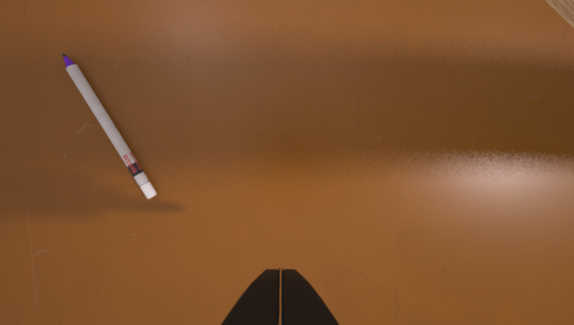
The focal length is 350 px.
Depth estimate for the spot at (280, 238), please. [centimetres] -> 27.6
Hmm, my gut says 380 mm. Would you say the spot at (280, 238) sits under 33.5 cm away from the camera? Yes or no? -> Yes.
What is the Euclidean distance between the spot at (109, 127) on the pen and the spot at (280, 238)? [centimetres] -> 15.4
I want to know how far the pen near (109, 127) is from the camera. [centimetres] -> 25.6
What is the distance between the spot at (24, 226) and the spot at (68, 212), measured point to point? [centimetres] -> 3.8
